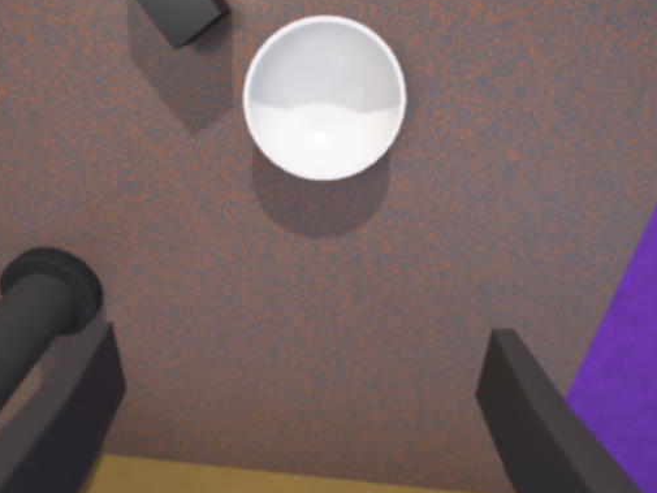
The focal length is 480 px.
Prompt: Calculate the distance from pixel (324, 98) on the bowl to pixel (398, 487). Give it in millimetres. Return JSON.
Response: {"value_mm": 464}

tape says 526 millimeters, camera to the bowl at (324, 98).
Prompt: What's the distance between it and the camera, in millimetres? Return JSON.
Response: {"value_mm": 526}

